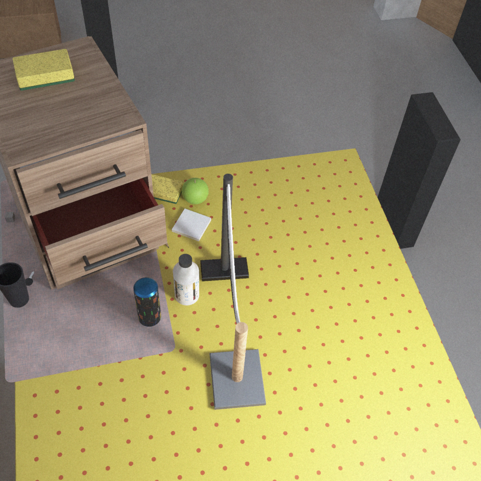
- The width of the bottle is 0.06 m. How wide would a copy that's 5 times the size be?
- 0.3 m
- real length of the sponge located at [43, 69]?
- 0.12 m
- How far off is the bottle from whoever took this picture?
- 1.53 m
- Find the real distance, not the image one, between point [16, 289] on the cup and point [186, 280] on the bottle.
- 0.4 m
